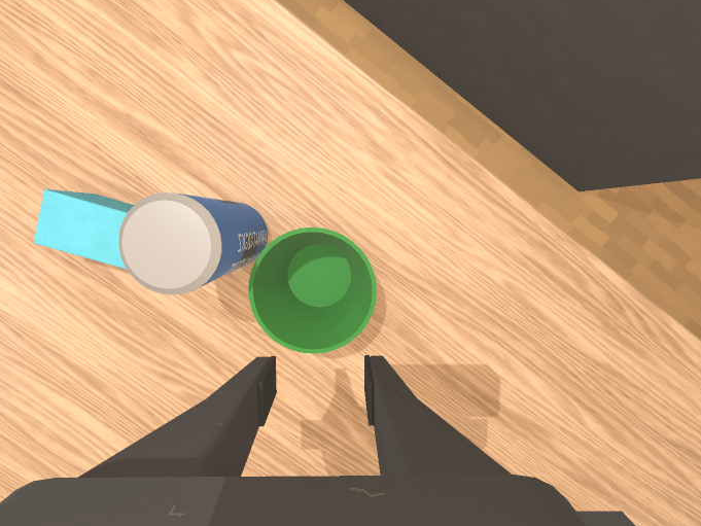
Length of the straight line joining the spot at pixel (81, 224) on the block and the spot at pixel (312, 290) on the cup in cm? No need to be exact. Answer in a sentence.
Between the spot at pixel (81, 224) on the block and the spot at pixel (312, 290) on the cup, the distance is 17 centimeters.

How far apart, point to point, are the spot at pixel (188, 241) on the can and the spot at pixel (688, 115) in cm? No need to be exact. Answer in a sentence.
The Euclidean distance from the spot at pixel (188, 241) on the can to the spot at pixel (688, 115) measures 76 centimeters.

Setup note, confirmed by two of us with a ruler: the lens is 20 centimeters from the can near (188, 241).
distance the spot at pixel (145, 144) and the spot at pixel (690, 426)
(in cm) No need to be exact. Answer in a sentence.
The segment joining the spot at pixel (145, 144) and the spot at pixel (690, 426) has a length of 53 centimeters.

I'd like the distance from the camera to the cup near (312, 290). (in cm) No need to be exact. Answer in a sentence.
The distance from the camera to the cup near (312, 290) is 34 centimeters.

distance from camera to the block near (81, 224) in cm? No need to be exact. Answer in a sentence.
The camera sees the block near (81, 224) at a depth of 27 centimeters.

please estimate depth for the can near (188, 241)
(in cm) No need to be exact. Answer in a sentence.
The z-distance from the camera to the can near (188, 241) is 20 centimeters.

